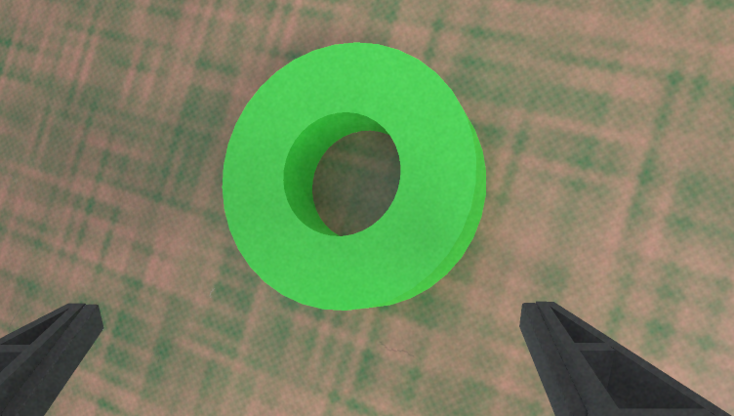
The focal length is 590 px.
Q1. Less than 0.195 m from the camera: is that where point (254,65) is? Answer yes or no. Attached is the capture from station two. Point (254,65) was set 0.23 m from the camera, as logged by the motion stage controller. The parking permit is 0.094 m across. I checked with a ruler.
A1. No

